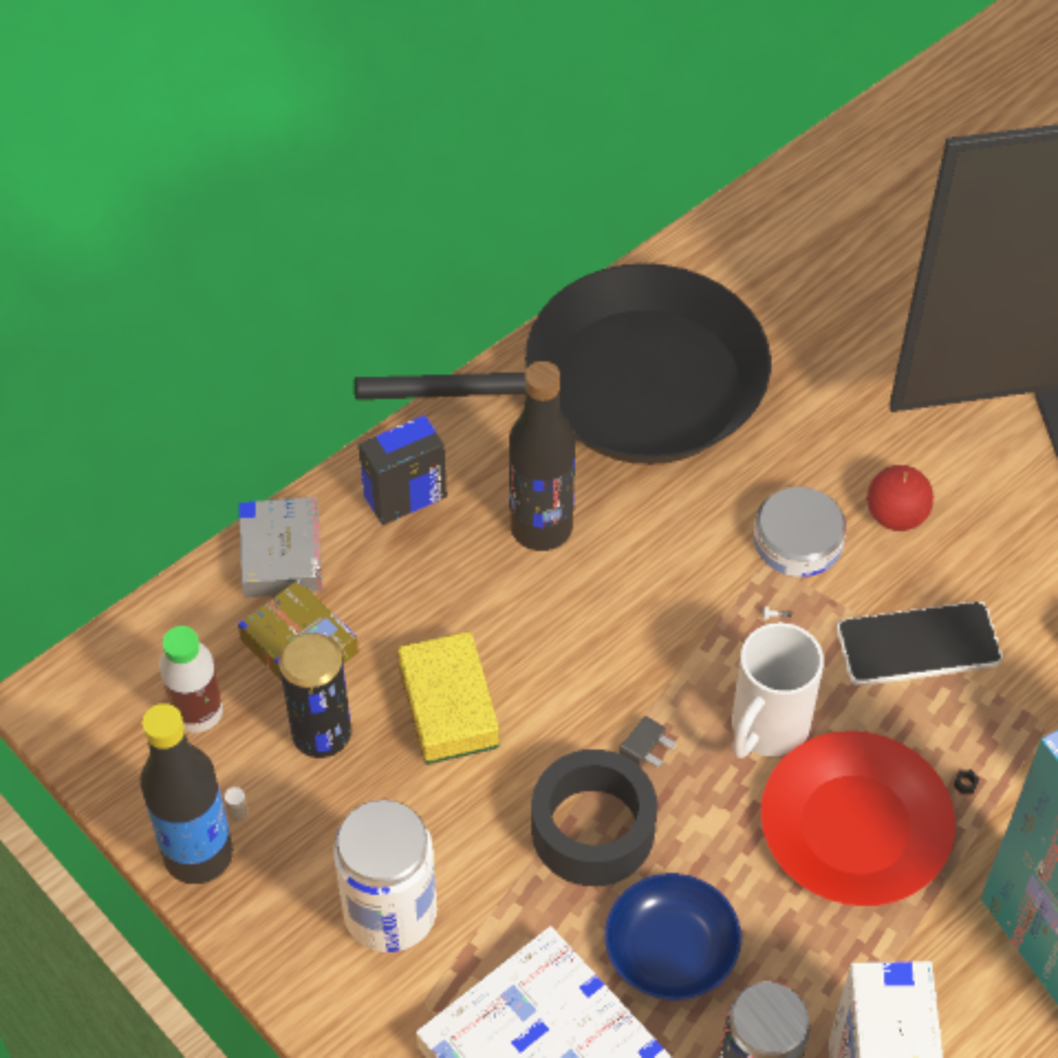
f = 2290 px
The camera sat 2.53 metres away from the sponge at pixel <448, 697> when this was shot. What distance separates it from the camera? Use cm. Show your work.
Depth ≈ 253.0 cm (from the question)
There's nothing to calculate: the depth is 253.0 cm.
